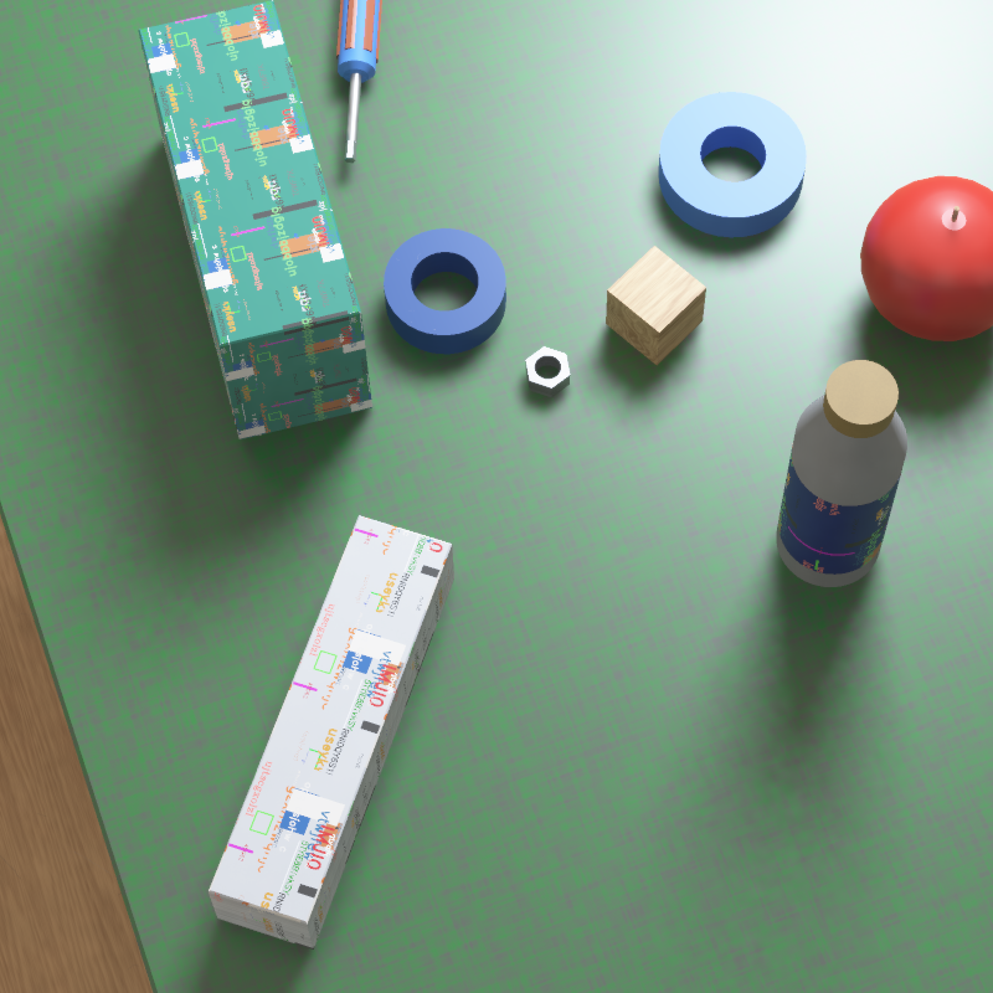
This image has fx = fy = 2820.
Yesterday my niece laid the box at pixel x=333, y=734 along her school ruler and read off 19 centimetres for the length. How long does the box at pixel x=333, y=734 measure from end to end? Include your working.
Physical size = 19.0 cm, as given
So the length is 19.0 cm.
